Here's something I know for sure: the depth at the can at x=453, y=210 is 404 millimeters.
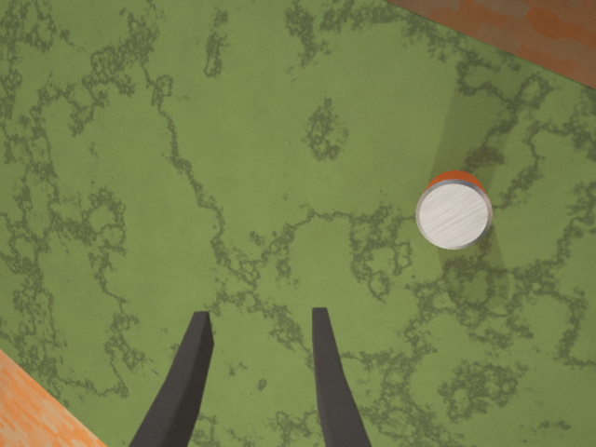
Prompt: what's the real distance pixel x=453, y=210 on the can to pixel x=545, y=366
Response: I get 304 millimeters.

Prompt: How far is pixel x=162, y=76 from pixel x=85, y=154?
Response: It comes to 252 millimeters.

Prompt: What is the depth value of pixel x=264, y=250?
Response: It's 666 millimeters away.

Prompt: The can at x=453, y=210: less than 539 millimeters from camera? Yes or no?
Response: yes

